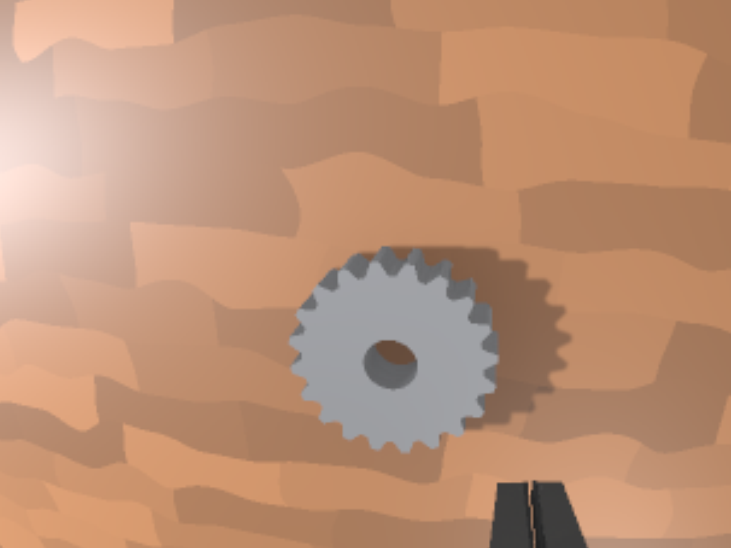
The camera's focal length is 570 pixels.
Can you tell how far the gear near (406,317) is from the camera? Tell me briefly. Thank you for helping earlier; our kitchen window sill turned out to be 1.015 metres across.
The distance from the camera to the gear near (406,317) is 0.15 metres.
